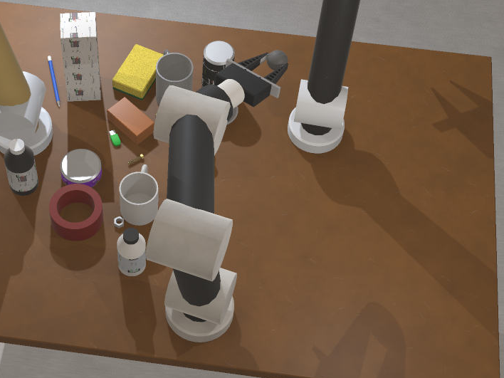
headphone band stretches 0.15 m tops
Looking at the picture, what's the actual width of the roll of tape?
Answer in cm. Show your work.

Depth ≈ 216.8 cm
Opposite edges: (50, 214), (102, 210)
Apparent span = √((102 − 50)² + (214 − 210)²) = 52 px
Focal length ≈ 1090 px
Actual span = depth × apparent span ÷ focal length = 216.8 × 52 ÷ 1090 = 10.3 cm
